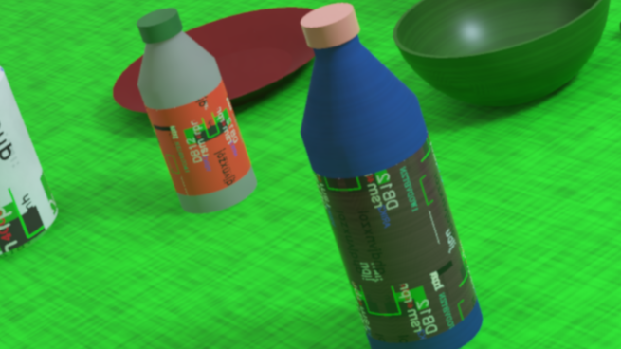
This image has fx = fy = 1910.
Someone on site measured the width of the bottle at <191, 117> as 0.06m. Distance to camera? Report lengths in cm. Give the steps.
True size = 6.0 cm (given)
Edges: (152, 123), (227, 96)
Size in pixels = √((227 - 152)² + (123 - 96)²) = 80 px
Depth = focal length × true size / size in pixels = 1910 × 6.0 / 80 = 143.2 cm
